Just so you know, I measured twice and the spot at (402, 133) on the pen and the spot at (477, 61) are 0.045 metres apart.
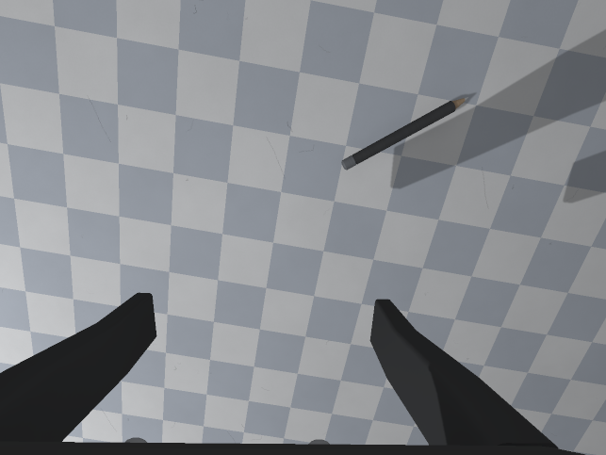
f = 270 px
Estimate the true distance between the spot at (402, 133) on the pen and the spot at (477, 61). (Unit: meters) 0.045
